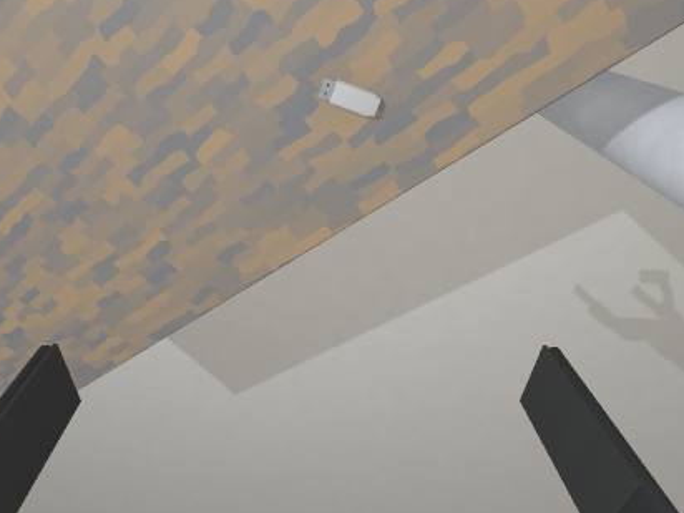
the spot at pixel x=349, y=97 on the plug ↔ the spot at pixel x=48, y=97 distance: 24 cm
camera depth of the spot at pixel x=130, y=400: 197 cm
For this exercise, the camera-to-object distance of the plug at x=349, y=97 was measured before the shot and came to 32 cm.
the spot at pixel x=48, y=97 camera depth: 33 cm
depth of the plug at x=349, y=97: 32 cm
